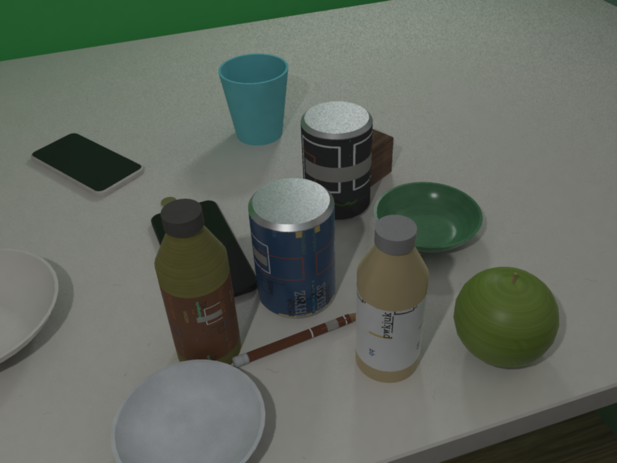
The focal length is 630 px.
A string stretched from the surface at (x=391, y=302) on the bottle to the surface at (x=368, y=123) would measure 9.3in.
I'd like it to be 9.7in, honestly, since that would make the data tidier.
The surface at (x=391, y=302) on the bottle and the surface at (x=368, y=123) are 9.3in apart.
